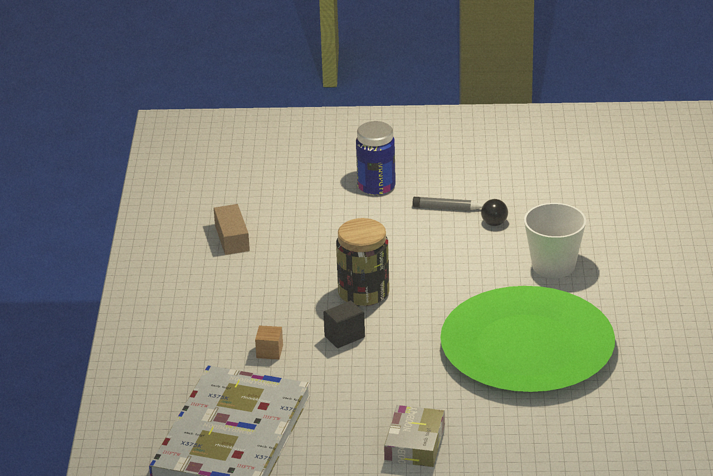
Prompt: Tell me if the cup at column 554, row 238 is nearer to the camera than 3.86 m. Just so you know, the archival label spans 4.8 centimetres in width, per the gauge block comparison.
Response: yes

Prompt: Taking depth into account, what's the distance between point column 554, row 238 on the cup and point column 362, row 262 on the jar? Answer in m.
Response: roughly 0.28 m

